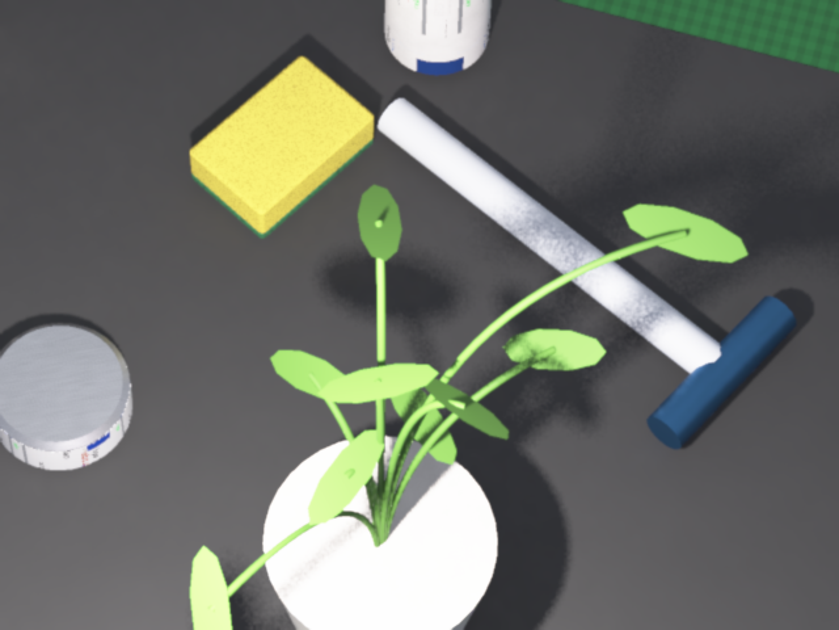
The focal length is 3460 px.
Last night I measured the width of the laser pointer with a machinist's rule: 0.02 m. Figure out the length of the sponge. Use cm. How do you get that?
Depth ≈ 214.2 cm
Endpoints: (219, 201), (343, 92)
Apparent span = √((343 - 219)² + (201 - 92)²) = 165 px
Actual span = depth × apparent span / focal length = 214.2 × 165 / 3460 = 10.2 cm
